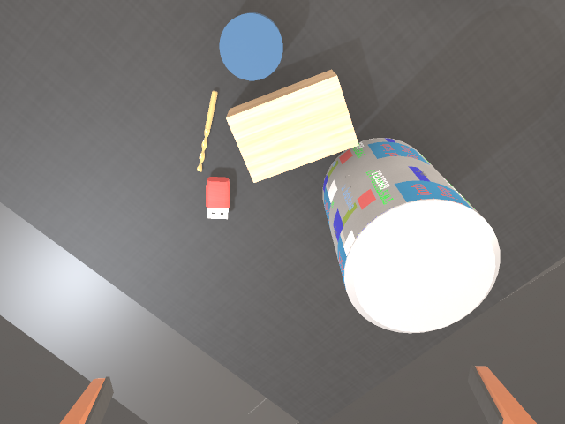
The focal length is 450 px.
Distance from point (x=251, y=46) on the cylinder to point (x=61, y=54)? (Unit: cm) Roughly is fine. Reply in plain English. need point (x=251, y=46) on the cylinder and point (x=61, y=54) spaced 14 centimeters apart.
The straight-line distance between point (x=251, y=46) on the cylinder and point (x=61, y=54) is 12 centimeters.

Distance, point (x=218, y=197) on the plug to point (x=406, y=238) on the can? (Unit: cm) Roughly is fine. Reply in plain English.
The segment joining point (x=218, y=197) on the plug and point (x=406, y=238) on the can has a length of 14 centimeters.

